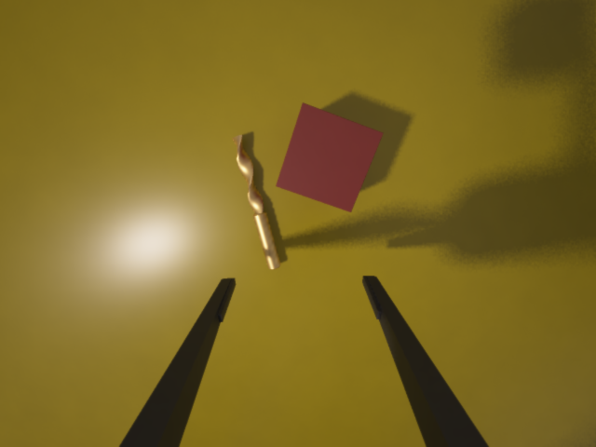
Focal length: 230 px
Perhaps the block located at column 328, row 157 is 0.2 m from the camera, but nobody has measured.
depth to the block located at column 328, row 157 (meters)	0.12
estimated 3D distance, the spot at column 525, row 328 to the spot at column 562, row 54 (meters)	0.2
